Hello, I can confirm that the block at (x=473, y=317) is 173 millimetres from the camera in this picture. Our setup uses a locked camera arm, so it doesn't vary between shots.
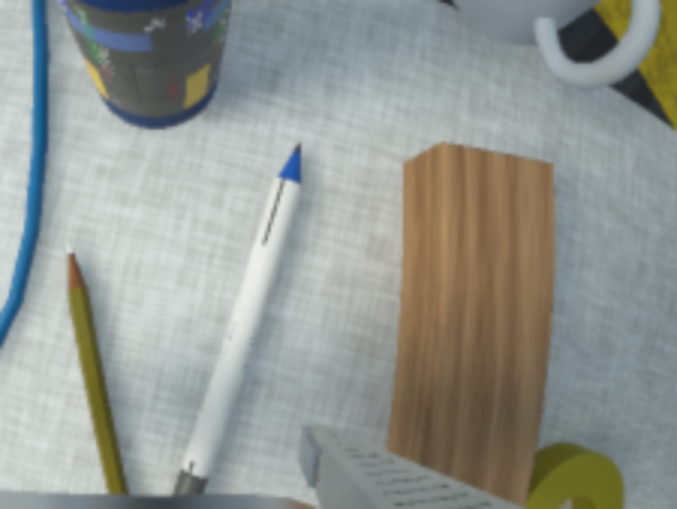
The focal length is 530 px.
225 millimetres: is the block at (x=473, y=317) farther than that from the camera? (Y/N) N
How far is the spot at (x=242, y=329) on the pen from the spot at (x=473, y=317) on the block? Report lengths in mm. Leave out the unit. 78
